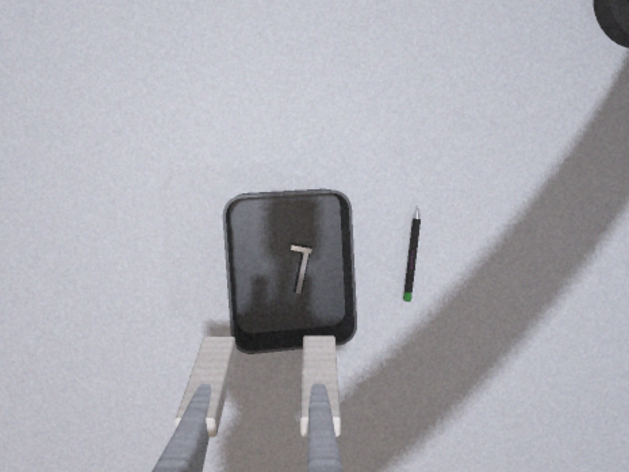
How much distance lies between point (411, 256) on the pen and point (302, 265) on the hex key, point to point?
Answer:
9.7 cm
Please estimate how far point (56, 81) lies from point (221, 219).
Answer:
16.7 cm
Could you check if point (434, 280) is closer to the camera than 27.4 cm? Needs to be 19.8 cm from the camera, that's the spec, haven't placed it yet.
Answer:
no
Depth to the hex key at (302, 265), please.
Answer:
35.5 cm
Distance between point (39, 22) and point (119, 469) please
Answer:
37.1 cm
